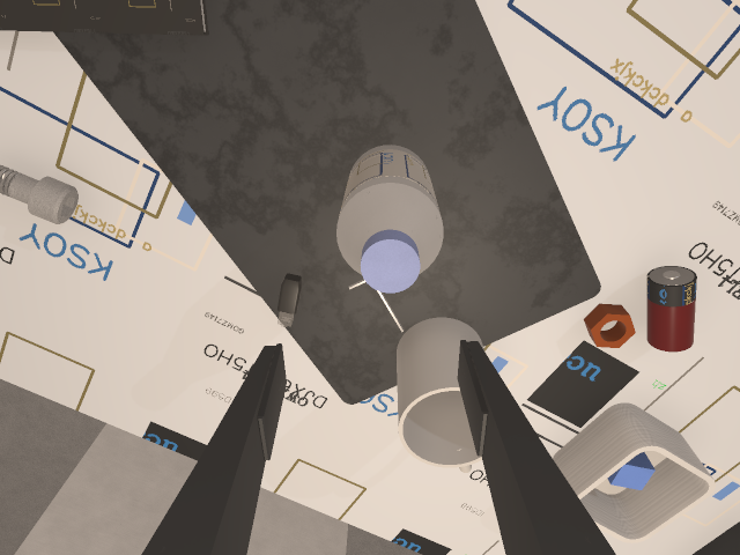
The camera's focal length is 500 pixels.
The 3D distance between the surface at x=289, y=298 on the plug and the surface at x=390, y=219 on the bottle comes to 170mm.
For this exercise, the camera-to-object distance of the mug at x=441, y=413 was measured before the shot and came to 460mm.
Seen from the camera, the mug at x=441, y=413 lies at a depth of 460mm.
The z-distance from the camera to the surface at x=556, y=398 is 498mm.
